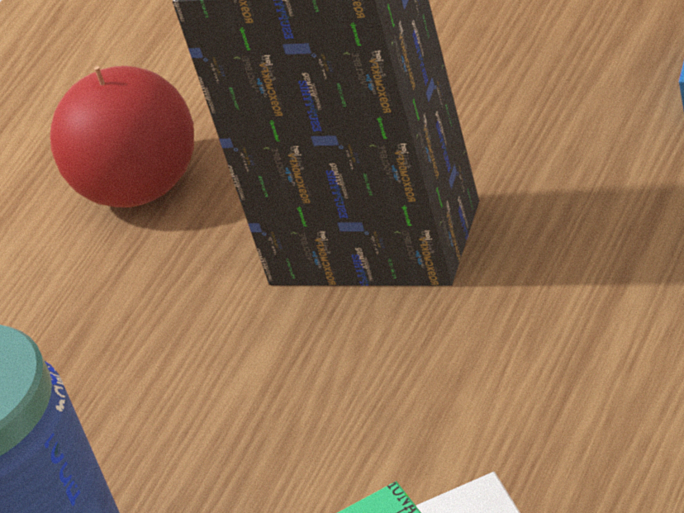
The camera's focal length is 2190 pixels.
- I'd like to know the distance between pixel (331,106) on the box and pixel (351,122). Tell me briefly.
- Around 1.2 cm.
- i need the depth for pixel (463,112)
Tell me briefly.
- That's 113.7 cm.
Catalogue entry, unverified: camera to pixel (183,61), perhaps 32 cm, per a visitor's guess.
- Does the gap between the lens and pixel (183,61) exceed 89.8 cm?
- Yes
